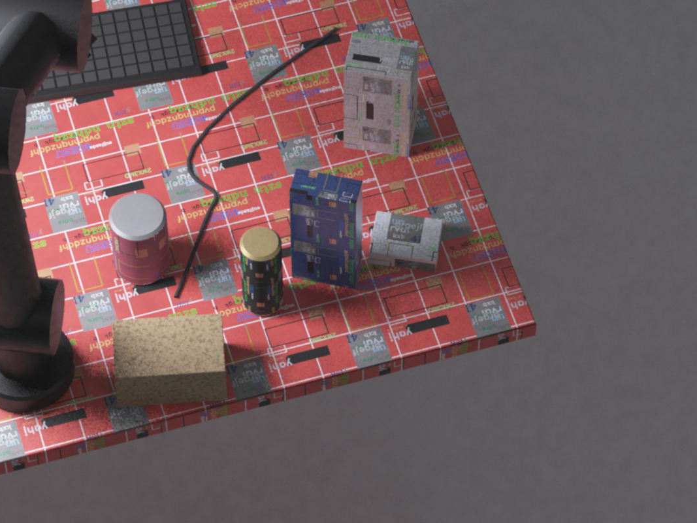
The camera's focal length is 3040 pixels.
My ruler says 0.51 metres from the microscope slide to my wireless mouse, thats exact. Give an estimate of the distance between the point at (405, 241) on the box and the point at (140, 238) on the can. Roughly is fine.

Just about 0.4 metres.

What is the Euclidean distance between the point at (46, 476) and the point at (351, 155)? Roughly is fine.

The distance is about 1.1 metres.

